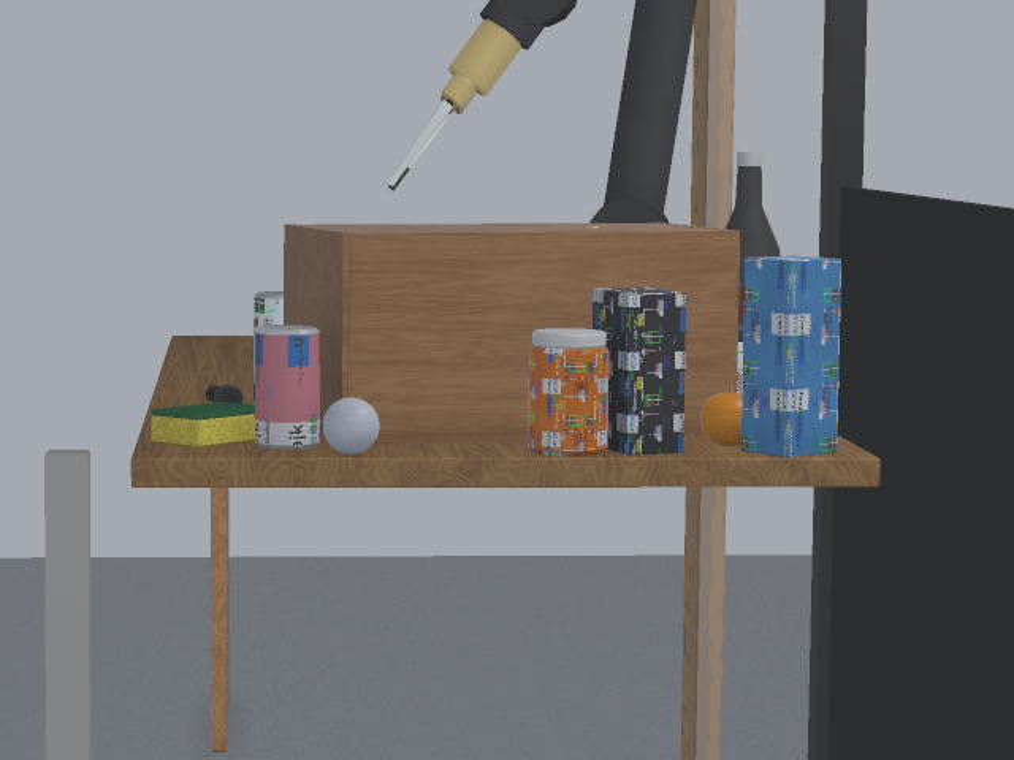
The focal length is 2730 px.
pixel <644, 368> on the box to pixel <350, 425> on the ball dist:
1 foot
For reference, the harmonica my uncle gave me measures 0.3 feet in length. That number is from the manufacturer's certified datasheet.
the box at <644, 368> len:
0.5 feet
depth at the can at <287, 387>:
9.1 feet
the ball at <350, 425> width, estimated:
0.2 feet
